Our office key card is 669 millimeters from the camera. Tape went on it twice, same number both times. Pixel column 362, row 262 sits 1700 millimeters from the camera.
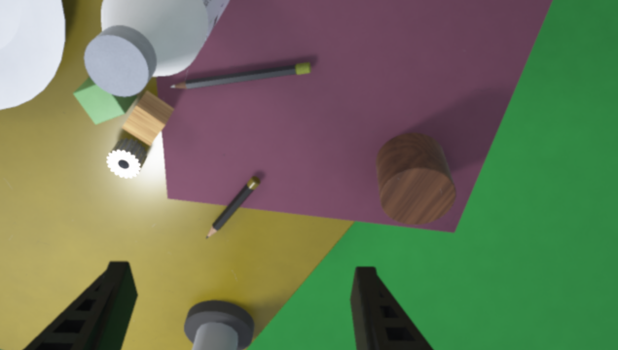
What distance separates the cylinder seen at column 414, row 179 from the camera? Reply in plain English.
That's 426 millimeters.
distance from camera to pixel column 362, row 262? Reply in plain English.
It's 1700 millimeters, as stated.
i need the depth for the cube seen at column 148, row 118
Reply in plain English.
The camera is 433 millimeters from the cube seen at column 148, row 118.
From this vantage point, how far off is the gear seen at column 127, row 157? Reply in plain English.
The depth is 471 millimeters.
